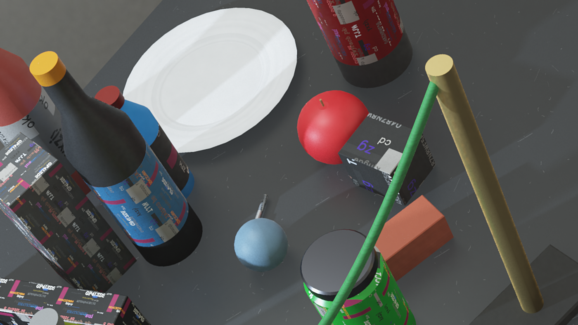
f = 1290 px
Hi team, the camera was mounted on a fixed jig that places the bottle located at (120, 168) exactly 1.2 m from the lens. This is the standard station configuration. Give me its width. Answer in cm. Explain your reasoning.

Distance = 120.0 cm (as stated)
Endpoints: (83, 178), (141, 134)
Apparent size = √((141 − 83)² + (178 − 134)²) = 73 px
Real size = distance × apparent size ÷ focal length = 120.0 × 73 ÷ 1290 = 6.8 cm
